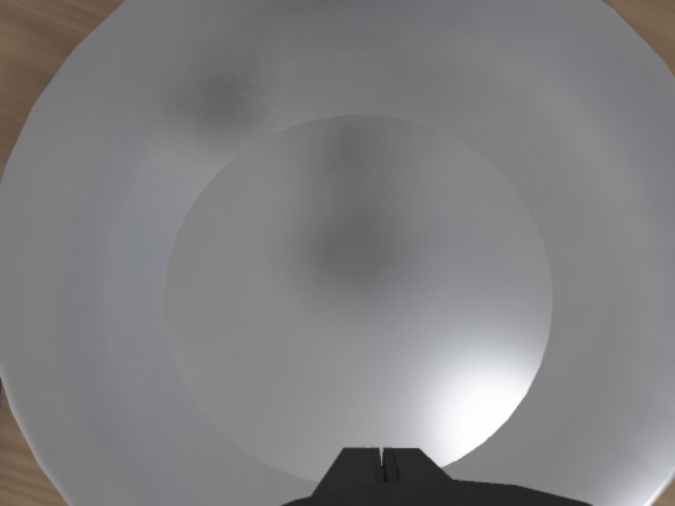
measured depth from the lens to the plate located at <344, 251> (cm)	19.4
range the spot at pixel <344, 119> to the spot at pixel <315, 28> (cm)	3.2
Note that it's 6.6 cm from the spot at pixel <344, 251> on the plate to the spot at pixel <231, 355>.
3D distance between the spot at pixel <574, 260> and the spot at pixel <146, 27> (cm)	18
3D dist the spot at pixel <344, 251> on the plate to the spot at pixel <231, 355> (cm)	6.6
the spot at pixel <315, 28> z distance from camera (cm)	18.1
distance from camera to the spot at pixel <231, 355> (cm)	21.8
